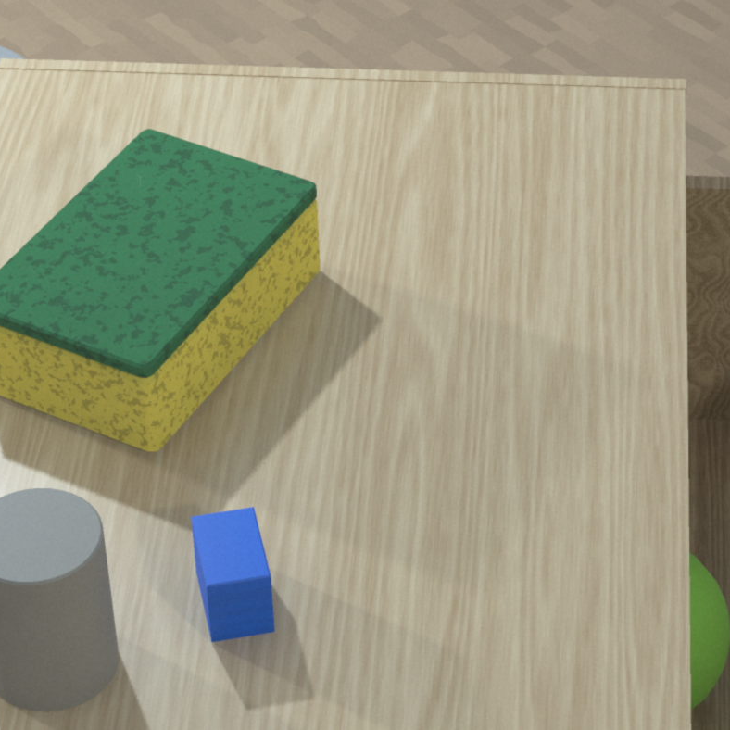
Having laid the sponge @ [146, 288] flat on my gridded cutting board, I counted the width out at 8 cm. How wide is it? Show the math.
True span = 8.0 cm (given)
There's nothing to calculate: the width is 8.0 cm.
